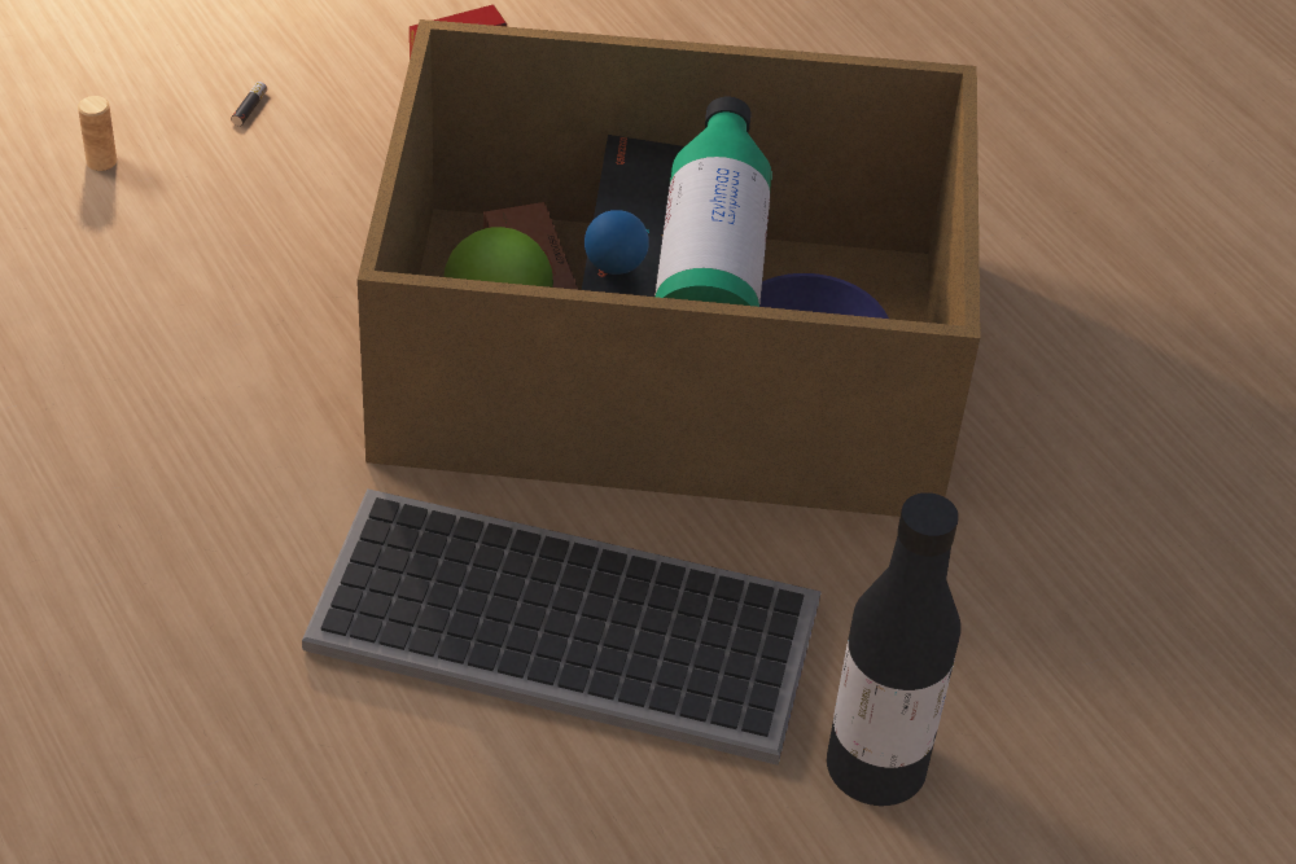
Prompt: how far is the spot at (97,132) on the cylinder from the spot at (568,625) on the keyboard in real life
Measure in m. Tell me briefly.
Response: approx 0.55 meters

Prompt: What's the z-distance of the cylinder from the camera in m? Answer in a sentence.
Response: It's roughly 1.78 meters from the lens.

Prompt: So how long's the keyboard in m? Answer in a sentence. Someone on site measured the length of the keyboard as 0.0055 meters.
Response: I think there's been a mix-up: it looks like 0.3 meters, not 0.0055 meters.

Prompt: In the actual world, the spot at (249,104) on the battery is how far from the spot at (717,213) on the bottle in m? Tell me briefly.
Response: approx 0.47 meters

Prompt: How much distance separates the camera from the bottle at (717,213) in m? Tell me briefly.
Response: 1.52 meters from the camera.

